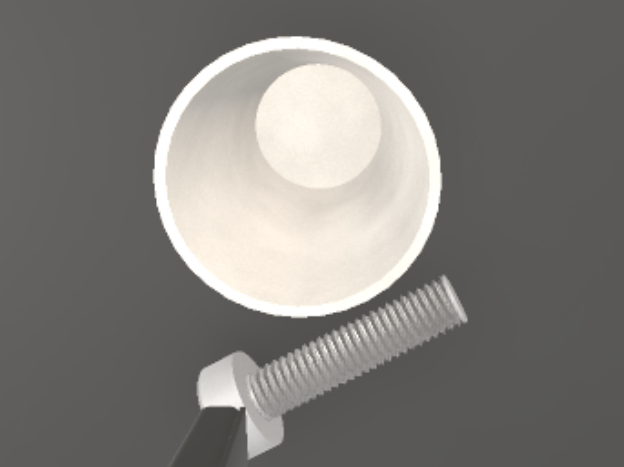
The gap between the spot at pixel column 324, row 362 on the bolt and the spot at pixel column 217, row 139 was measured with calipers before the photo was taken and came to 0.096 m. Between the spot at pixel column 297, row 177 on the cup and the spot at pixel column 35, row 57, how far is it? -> 0.104 m
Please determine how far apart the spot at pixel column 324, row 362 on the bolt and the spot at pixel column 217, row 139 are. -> That's given as 0.096 m.
